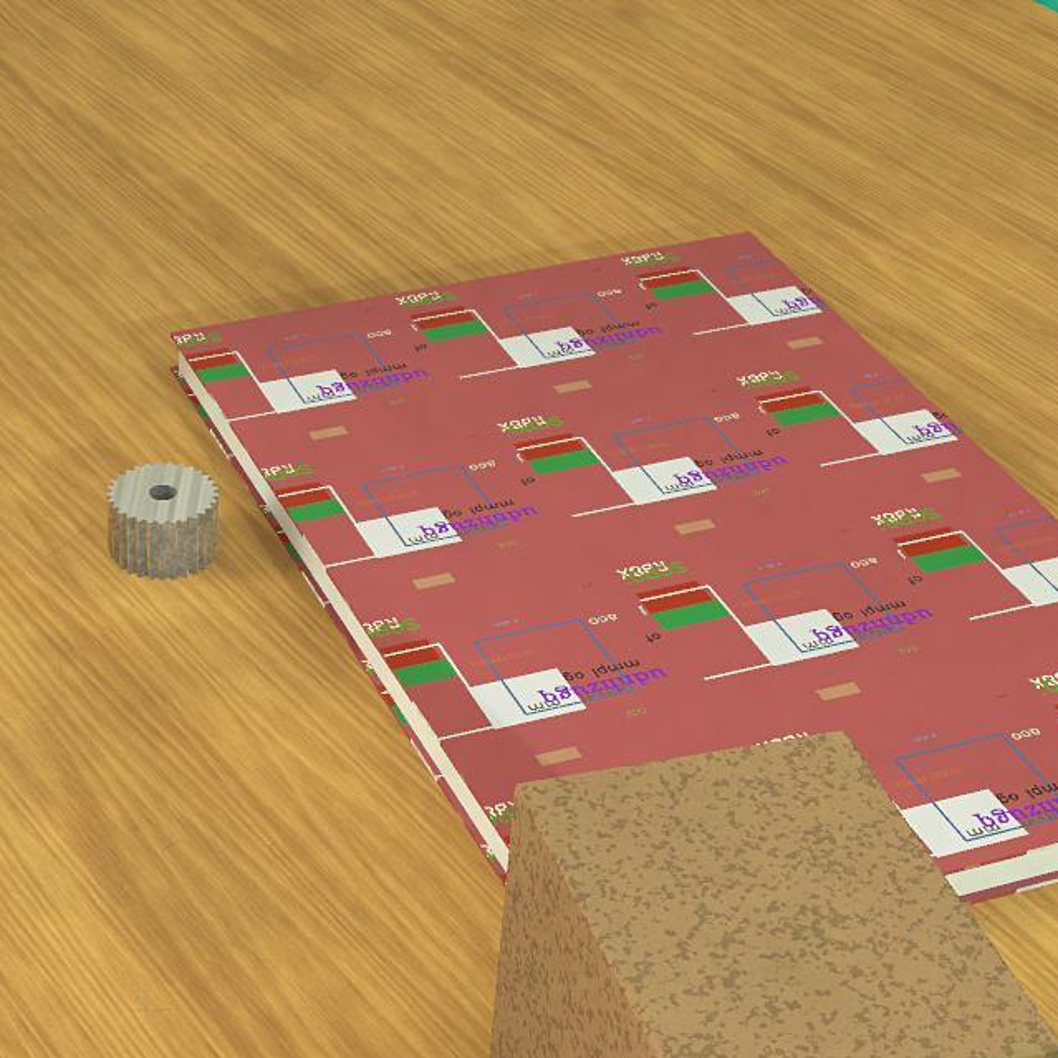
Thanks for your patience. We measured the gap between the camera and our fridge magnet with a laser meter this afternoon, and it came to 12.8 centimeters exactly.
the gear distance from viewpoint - 55.9 centimeters
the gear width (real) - 2.4 centimeters
